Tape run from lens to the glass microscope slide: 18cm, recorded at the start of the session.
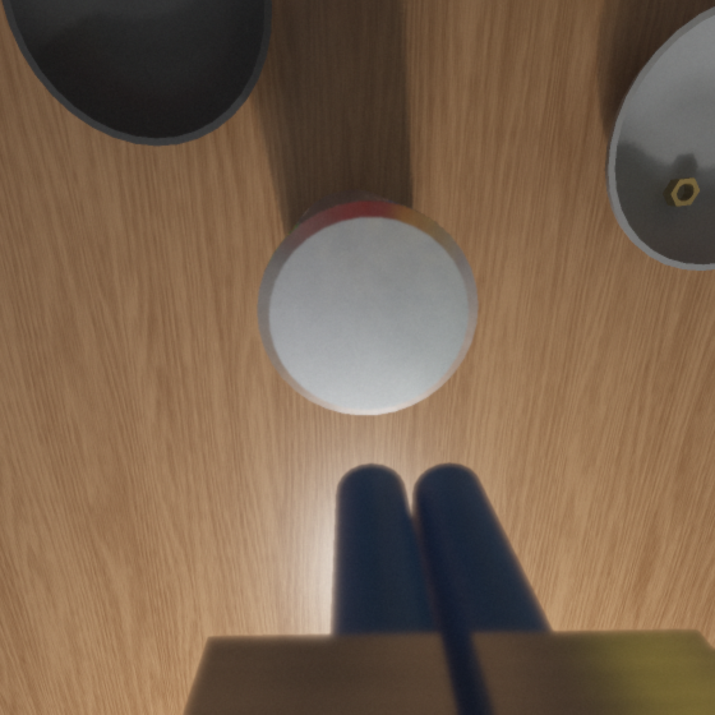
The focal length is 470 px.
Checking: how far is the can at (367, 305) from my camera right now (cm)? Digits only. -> 14
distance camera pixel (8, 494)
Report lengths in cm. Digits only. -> 29
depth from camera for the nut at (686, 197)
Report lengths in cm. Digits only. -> 24
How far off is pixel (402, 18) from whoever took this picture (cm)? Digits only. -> 21
